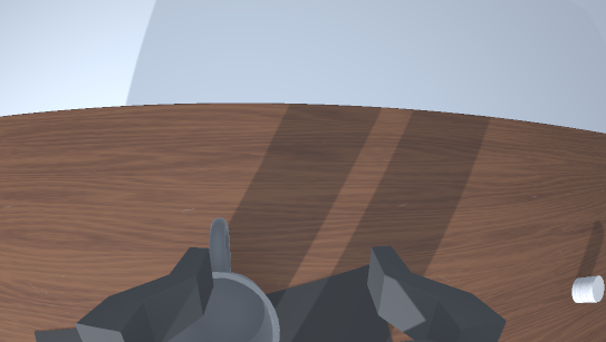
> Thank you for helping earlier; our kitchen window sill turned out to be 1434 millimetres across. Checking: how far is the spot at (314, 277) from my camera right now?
269 millimetres
